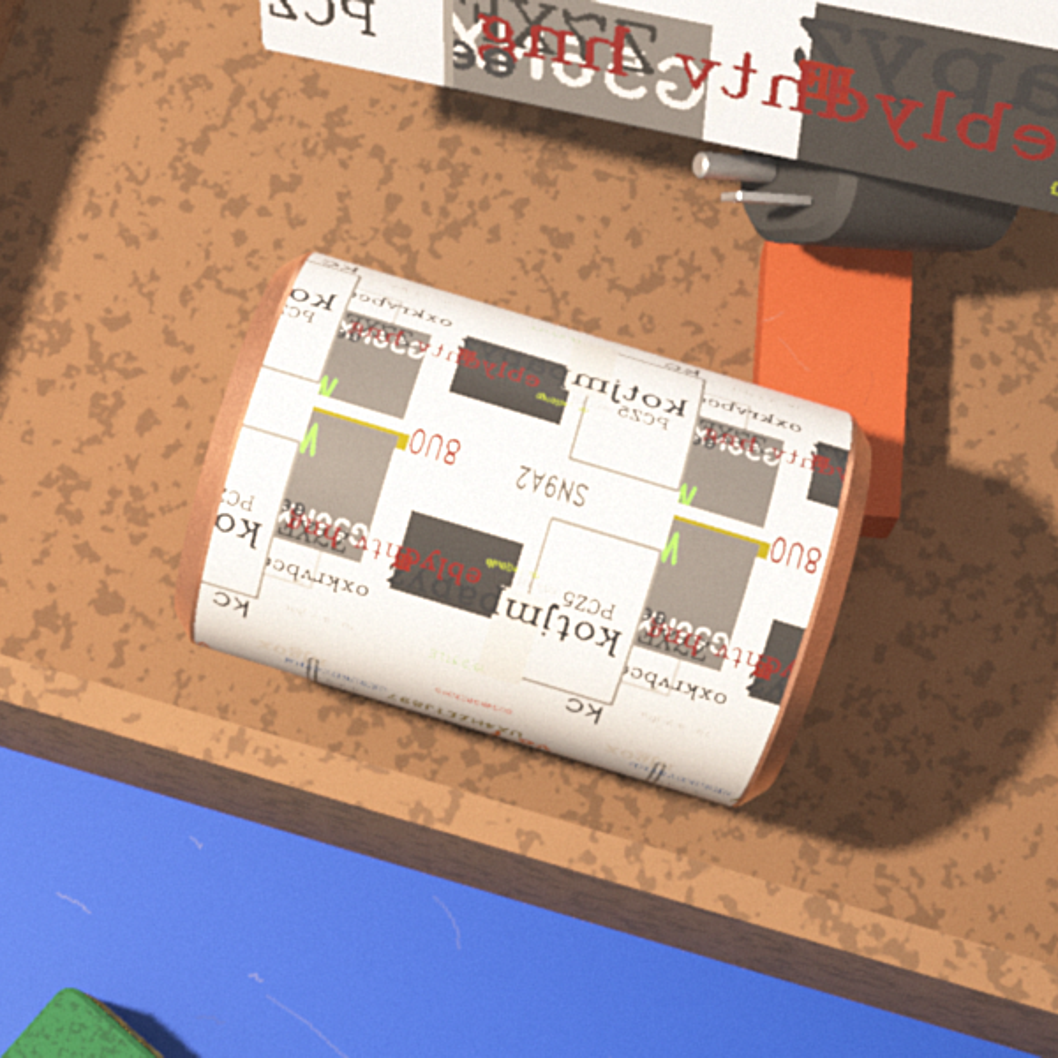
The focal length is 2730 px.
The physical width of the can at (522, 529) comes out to 0.072 m.
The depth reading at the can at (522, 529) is 0.456 m.
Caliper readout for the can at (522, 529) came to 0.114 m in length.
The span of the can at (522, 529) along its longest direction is 0.114 m.
